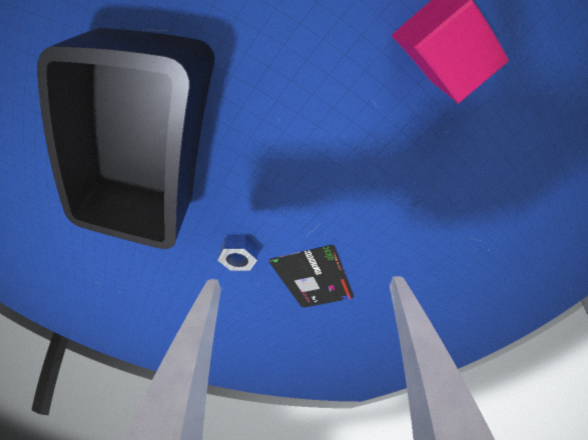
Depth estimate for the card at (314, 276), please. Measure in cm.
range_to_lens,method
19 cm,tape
19 cm

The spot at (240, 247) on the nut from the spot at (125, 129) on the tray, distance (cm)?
9 cm

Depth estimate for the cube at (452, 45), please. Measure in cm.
7 cm

